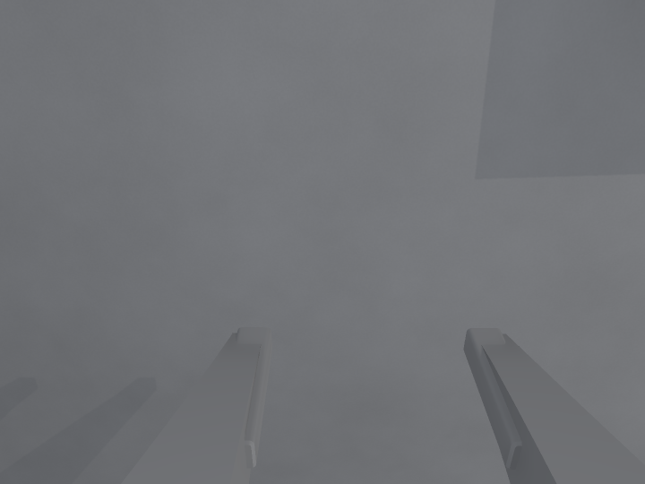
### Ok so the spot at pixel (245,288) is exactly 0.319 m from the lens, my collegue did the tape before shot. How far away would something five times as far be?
1.595 m.

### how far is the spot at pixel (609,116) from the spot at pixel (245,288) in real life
0.227 m.

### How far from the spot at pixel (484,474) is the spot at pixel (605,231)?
0.231 m.

